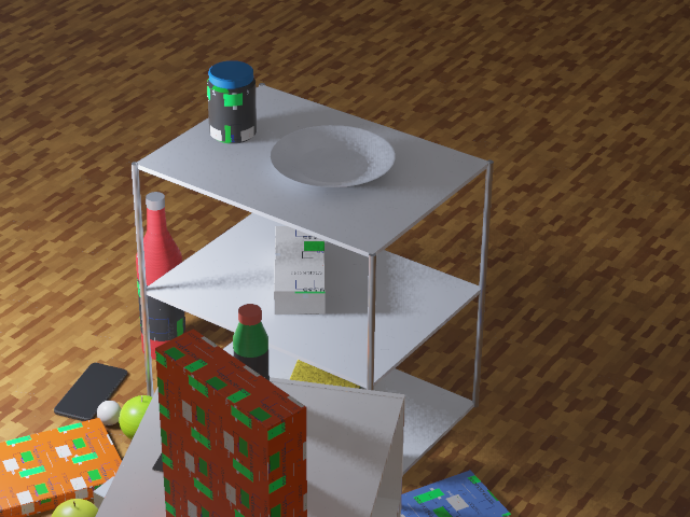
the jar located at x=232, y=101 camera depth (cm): 261
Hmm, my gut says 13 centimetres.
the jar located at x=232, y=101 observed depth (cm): 261
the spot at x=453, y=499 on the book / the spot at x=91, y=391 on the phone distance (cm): 64
